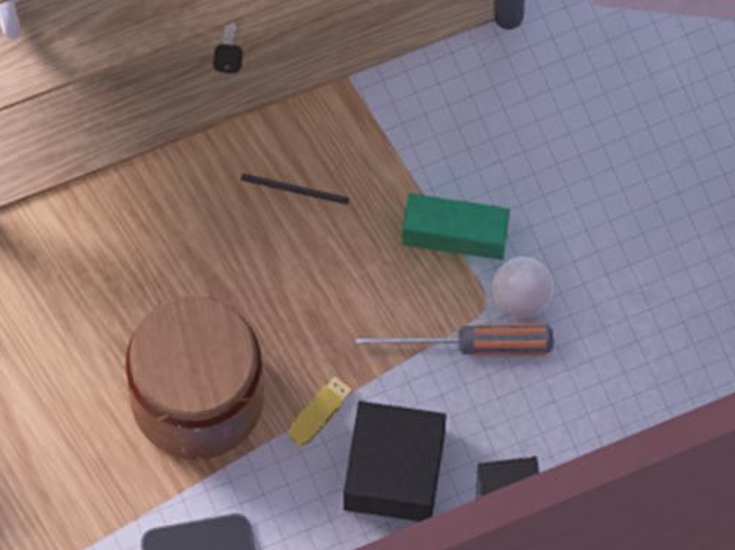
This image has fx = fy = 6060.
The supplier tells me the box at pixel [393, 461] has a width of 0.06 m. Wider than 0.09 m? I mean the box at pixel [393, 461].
No
